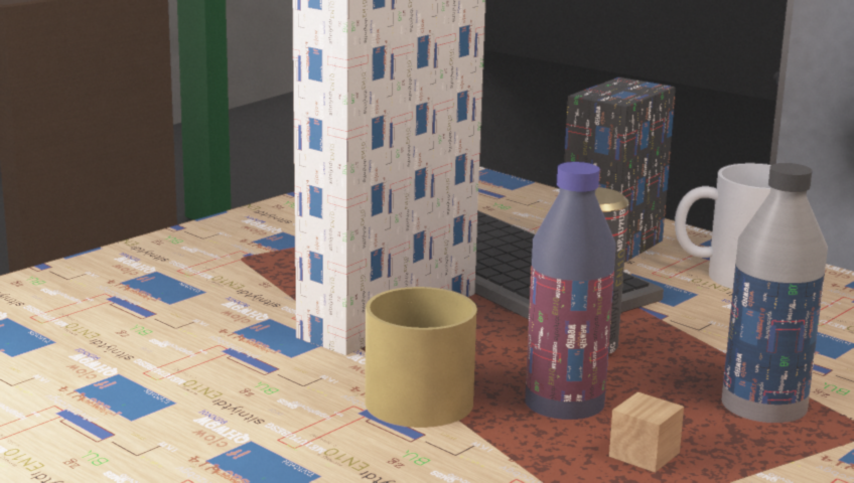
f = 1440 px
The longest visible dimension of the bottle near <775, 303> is 19.4 centimeters.
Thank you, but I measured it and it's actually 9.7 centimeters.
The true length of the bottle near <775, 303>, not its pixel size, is 9.7 centimeters.
